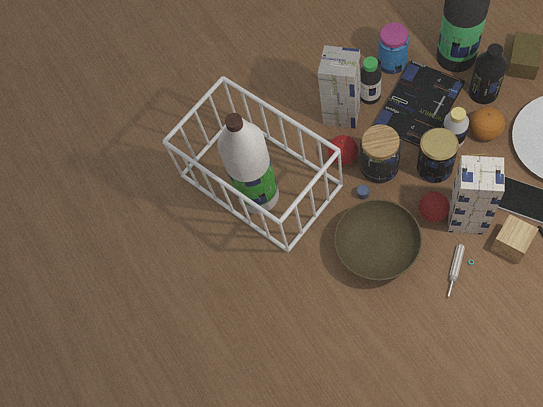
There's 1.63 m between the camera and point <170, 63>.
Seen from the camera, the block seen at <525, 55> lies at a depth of 1.46 m.
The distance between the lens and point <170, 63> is 1.63 m.
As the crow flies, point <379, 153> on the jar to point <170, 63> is 0.59 m.
